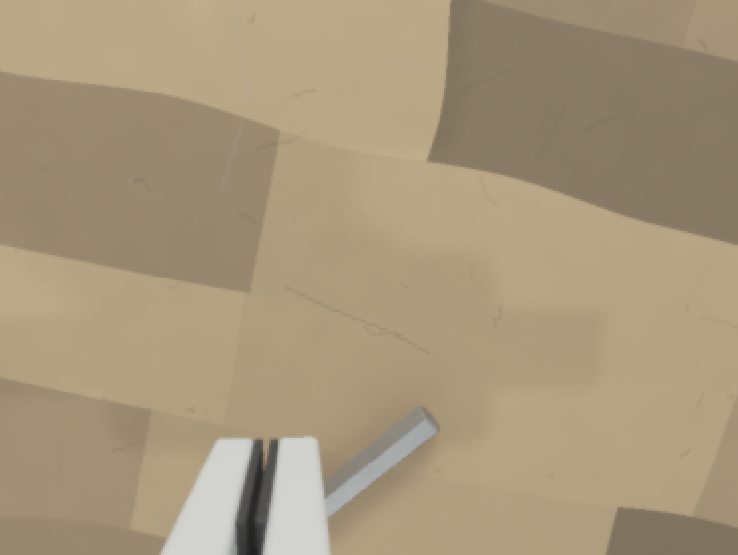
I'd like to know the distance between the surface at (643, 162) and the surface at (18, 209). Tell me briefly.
The straight-line distance between the surface at (643, 162) and the surface at (18, 209) is 145 mm.
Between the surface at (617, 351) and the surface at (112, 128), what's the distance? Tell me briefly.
From the surface at (617, 351) to the surface at (112, 128) it is 132 mm.
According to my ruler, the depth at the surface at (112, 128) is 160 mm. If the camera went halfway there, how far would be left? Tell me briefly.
Going by the figure you gave, it's 80 mm.
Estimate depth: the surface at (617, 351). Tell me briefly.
The depth of the surface at (617, 351) is 181 mm.
